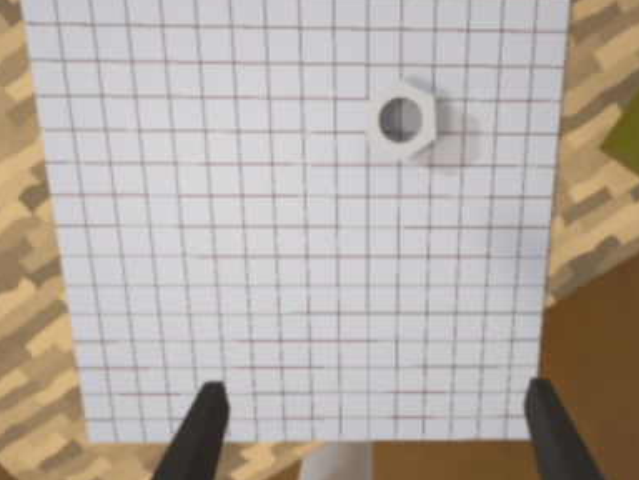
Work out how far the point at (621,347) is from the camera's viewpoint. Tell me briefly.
The point at (621,347) sits 38.2 inches from the camera.
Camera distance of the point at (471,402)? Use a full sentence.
The range from the camera to the point at (471,402) is 12.9 inches.
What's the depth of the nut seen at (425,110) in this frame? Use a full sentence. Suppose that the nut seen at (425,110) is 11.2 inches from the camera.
Measured from the camera, the nut seen at (425,110) is 11.2 inches away.
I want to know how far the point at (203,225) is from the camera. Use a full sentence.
The camera is separated from the point at (203,225) by 13.4 inches.
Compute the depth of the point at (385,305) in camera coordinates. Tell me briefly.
The depth of the point at (385,305) is 13.3 inches.
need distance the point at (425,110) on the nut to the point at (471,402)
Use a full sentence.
Taking depth into account, the point at (425,110) on the nut and the point at (471,402) are 8.3 inches apart.
